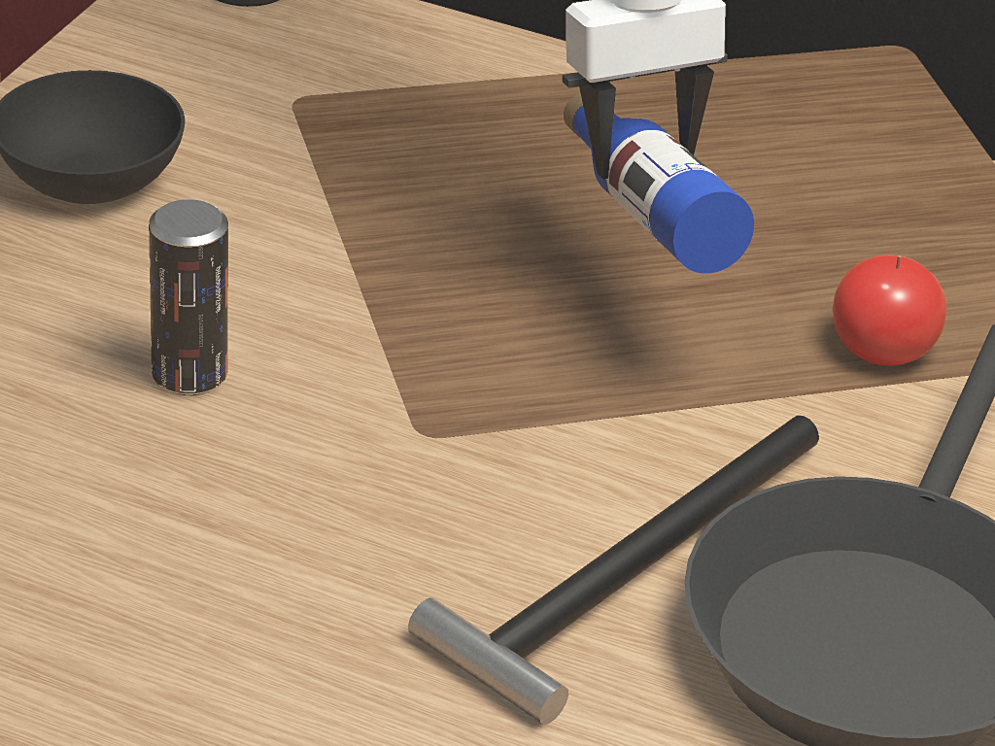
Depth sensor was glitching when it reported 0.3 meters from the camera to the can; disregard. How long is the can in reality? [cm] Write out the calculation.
Distance from the camera ≈ 184.1 cm
Edge pixels: (188, 199), (188, 394)
Size in pixels = 394 - 199 = 195 px
Focal length ≈ 2690 px
Real size = distance from the camera × size in pixels / focal length = 184.1 × 195 / 2690 = 13.3 cm
